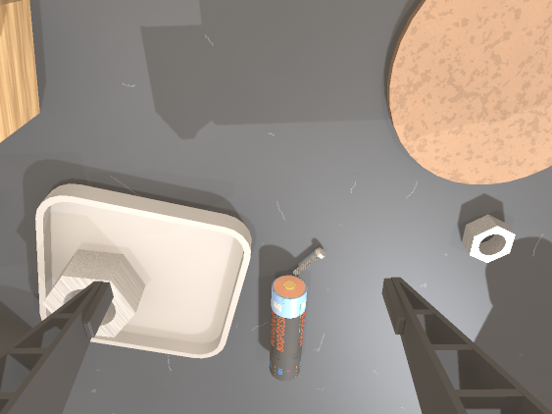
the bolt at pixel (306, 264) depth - 218 mm
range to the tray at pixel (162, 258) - 215 mm
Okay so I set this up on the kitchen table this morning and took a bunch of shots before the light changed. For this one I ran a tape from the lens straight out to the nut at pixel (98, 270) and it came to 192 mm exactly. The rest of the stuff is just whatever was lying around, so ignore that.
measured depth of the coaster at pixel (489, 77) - 163 mm
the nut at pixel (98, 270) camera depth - 192 mm
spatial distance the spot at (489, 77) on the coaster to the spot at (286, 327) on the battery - 142 mm
